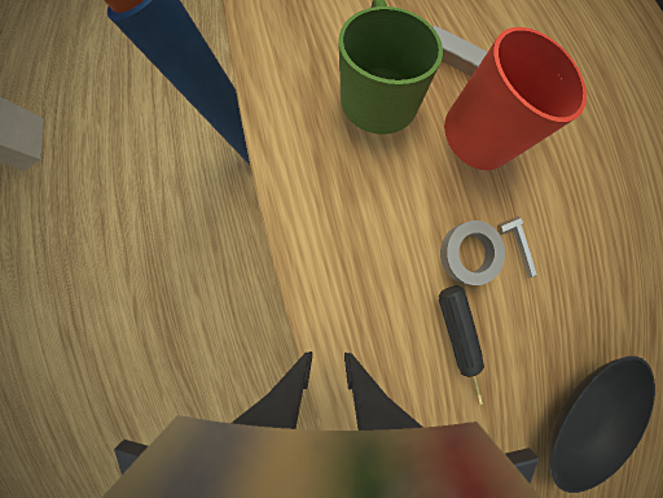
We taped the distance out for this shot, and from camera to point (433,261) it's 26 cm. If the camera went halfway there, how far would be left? 13 cm
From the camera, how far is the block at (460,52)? 24.7 cm
